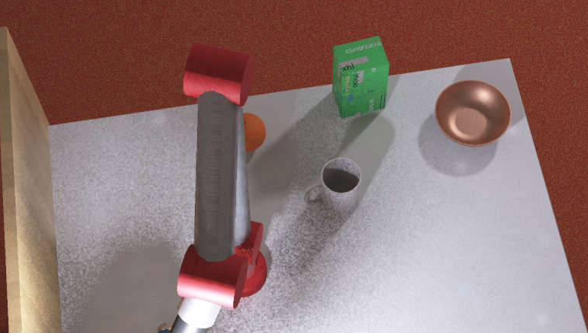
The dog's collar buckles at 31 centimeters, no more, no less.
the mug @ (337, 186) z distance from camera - 224 centimeters
